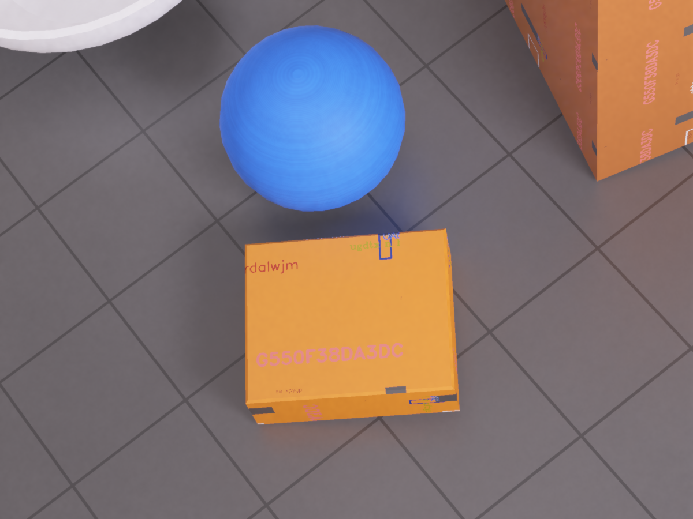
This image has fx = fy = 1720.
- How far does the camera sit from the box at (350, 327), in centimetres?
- Looks like 50.5 cm.
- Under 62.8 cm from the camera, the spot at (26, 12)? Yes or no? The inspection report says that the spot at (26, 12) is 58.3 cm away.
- yes
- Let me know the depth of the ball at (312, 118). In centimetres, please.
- The depth is 49.8 cm.
